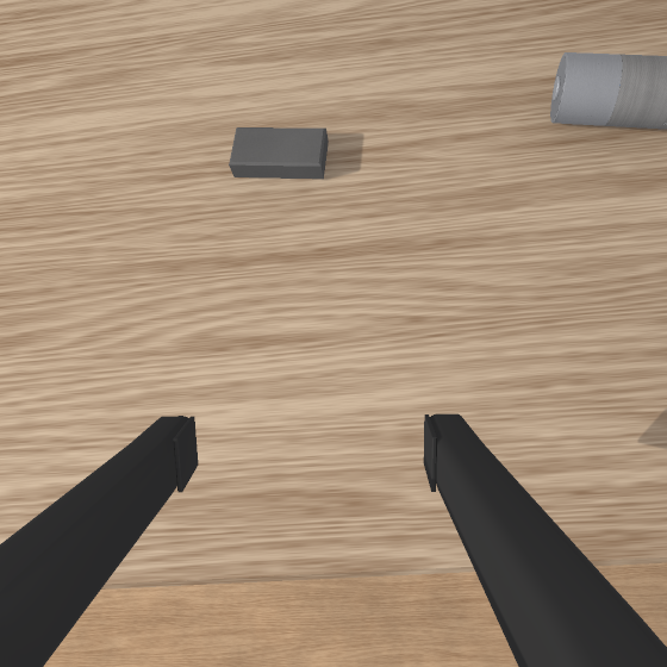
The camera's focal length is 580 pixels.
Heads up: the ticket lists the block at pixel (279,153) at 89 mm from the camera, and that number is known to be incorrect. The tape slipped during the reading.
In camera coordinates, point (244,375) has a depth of 271 mm.
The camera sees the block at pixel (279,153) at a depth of 300 mm.
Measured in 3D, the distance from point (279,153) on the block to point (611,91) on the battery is 164 mm.
